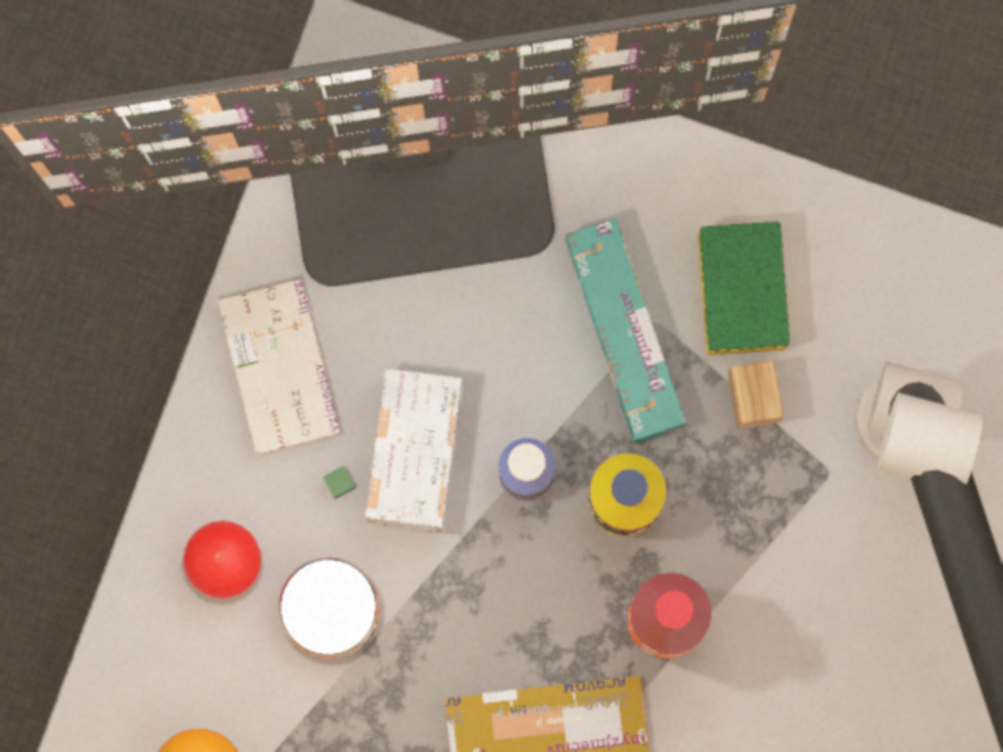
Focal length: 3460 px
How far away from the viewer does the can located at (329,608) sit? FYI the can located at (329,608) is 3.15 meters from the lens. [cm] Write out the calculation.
Distance ~ 315.0 cm (given)
Answer: 315.0 cm
